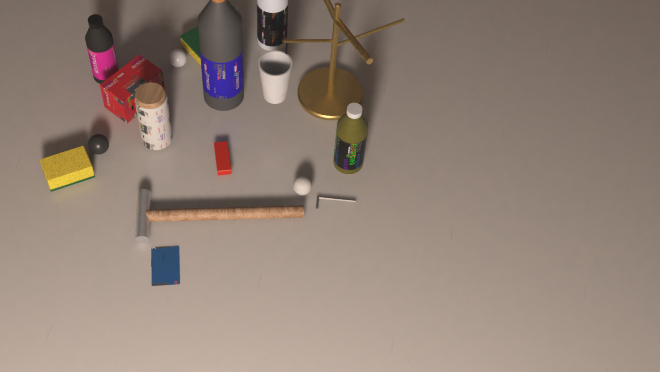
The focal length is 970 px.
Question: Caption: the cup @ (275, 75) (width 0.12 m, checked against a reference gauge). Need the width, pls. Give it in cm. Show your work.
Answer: True span = 12.0 cm (given)
There's nothing to calculate: the width is 12.0 cm.
